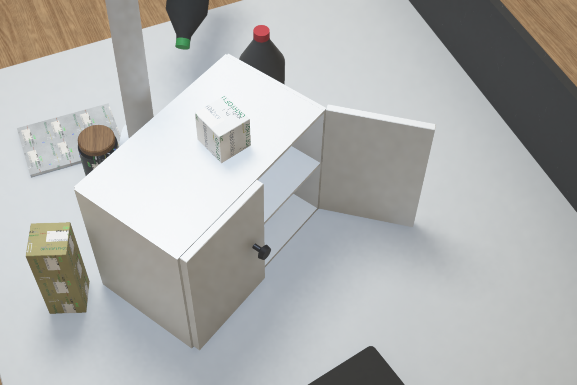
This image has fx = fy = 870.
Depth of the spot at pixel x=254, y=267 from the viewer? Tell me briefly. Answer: Roughly 1.55 metres from the viewpoint.
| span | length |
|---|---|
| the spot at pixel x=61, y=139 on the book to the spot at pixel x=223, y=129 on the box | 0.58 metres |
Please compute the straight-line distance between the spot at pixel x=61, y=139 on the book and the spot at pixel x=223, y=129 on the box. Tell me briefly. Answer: Straight line: 0.58 metres.
